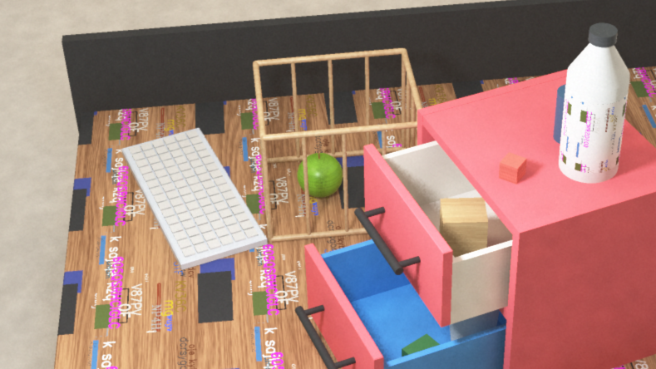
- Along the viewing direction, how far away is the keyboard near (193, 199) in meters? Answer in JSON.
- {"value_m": 1.91}
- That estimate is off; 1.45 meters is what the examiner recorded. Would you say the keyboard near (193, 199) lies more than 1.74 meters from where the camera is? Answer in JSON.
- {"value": false}
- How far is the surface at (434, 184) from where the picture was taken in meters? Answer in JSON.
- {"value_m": 1.26}
